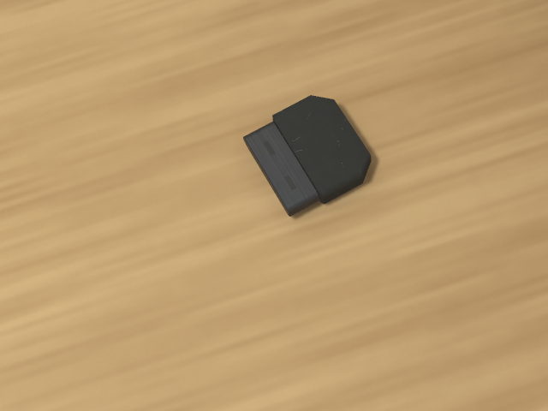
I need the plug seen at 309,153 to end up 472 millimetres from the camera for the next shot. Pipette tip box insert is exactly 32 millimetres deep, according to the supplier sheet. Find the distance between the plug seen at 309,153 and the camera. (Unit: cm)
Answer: 28.3 cm.
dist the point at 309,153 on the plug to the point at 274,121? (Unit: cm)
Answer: 1.7 cm.
